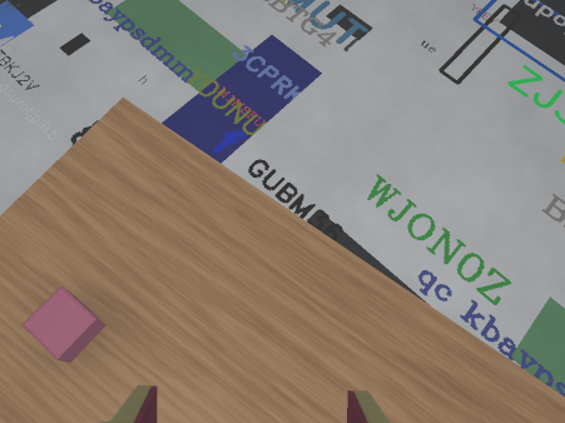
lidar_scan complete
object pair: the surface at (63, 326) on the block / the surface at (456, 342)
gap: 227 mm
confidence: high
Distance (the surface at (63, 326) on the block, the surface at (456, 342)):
227 mm
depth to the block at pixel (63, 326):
236 mm
